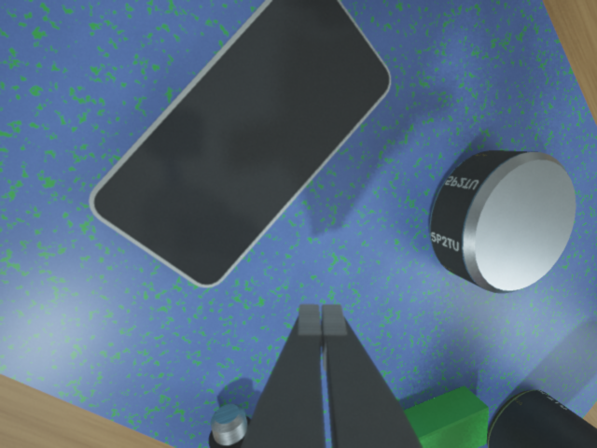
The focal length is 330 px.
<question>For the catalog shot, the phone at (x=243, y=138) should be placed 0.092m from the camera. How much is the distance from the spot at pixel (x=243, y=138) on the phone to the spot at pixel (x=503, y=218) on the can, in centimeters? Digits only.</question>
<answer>14.5</answer>
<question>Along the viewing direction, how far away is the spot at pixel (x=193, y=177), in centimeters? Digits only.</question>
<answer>15.1</answer>
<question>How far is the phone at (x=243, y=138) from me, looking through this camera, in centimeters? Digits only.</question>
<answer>15.4</answer>
